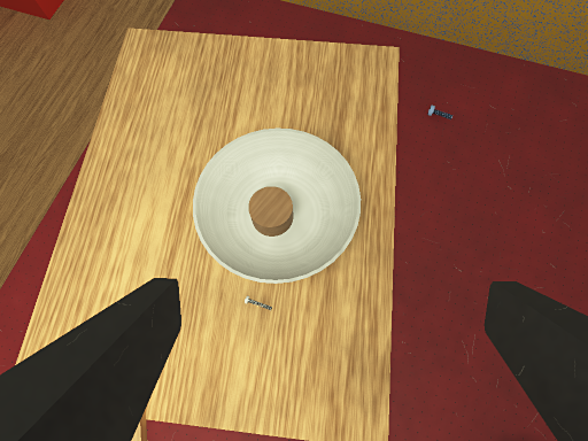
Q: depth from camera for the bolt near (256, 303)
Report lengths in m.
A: roughly 0.381 meters
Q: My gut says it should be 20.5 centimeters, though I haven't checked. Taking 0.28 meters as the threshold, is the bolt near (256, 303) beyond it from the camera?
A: yes
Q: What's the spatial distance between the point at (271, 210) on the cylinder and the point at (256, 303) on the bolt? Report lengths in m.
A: roughly 0.089 meters
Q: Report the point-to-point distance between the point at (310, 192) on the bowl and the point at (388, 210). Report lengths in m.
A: roughly 0.083 meters
